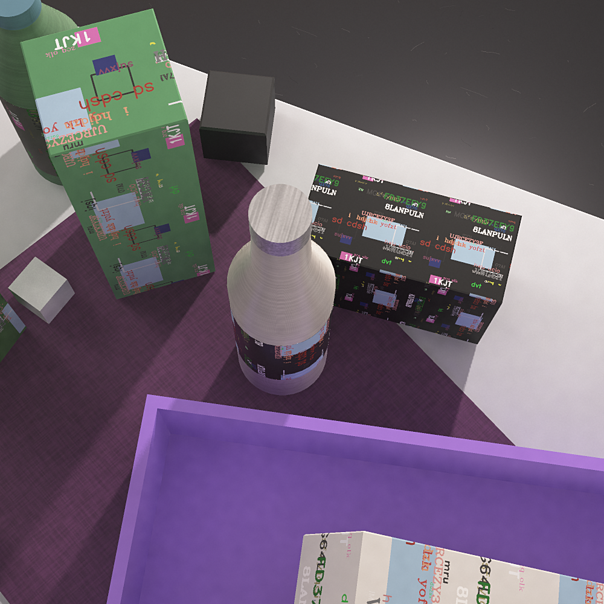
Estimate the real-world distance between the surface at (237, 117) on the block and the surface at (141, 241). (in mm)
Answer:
127
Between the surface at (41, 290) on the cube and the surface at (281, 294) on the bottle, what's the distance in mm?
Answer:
220
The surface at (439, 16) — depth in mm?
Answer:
1577
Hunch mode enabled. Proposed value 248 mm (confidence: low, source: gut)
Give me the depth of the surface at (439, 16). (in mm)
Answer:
1577
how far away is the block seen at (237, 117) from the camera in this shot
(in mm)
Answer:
711
